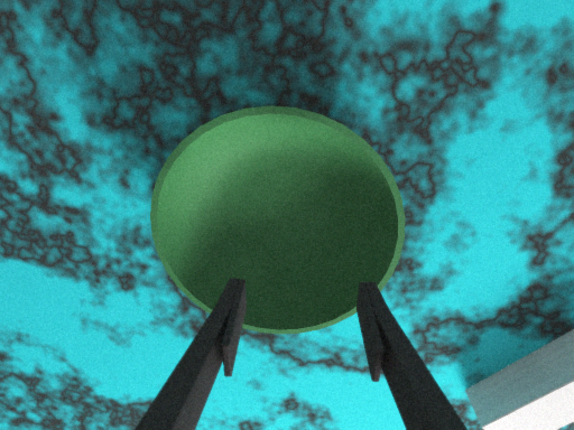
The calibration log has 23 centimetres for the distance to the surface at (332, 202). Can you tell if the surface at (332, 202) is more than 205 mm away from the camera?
Yes.
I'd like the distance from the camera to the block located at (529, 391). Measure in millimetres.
260 mm.
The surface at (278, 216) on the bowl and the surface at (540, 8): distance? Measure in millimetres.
It comes to 181 mm.
